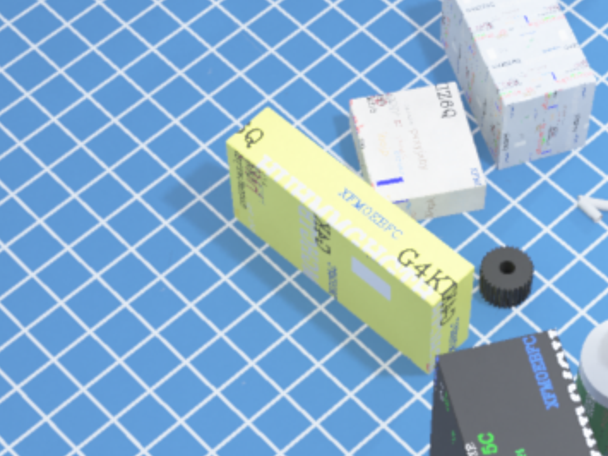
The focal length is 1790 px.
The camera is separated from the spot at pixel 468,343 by 114.2 cm.
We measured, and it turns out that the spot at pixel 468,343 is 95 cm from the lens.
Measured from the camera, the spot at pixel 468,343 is 95 cm away.
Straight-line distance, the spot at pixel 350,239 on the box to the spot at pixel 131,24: 25 cm.
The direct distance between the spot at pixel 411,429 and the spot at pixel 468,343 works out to 6 cm.
